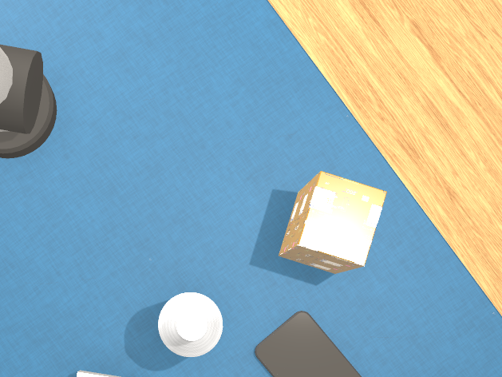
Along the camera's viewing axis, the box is 30.6 inches out.
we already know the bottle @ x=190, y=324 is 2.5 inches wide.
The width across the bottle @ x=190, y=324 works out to 2.5 inches.
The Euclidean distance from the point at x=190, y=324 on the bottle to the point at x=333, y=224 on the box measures 6.6 inches.
